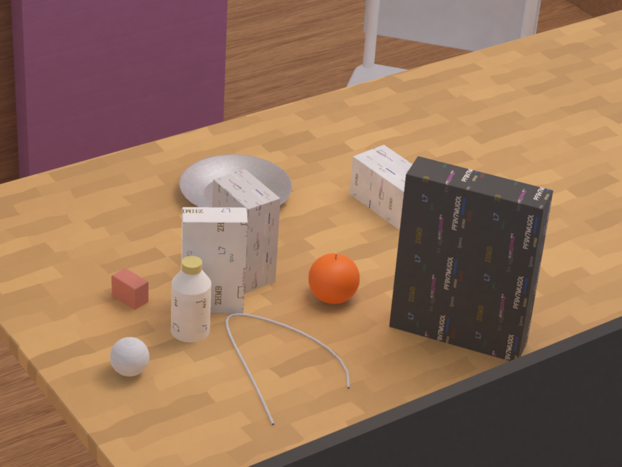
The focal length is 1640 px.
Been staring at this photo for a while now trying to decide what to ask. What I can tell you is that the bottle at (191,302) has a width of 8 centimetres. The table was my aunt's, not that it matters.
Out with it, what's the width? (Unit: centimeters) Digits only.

8

